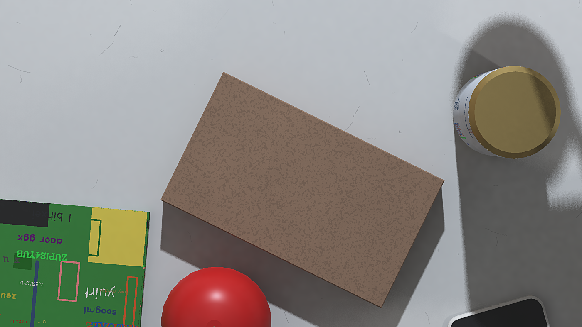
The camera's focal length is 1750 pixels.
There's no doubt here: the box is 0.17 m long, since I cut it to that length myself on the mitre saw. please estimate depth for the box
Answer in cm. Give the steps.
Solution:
True size = 17.0 cm, as given
Endpoints: (191, 135), (413, 244)
Apparent size = √((413 − 191)² + (244 − 135)²) = 247 px
Depth = focal length × true size / apparent size = 1750 × 17.0 / 247 = 120.4 cm
